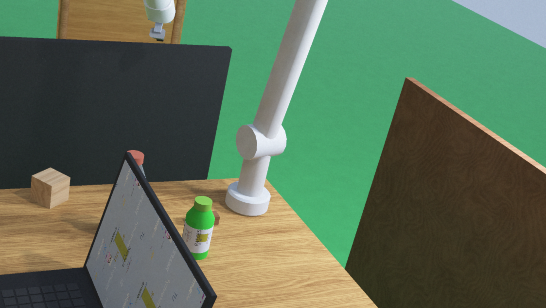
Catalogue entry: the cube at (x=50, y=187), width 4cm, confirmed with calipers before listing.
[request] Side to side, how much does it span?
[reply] 4cm
